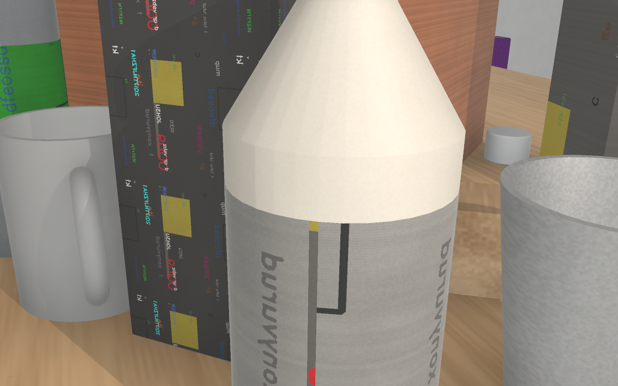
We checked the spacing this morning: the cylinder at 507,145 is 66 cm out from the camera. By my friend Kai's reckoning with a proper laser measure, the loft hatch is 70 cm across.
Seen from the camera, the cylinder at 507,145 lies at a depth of 66 cm.
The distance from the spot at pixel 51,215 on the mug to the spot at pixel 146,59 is 11.4 cm.
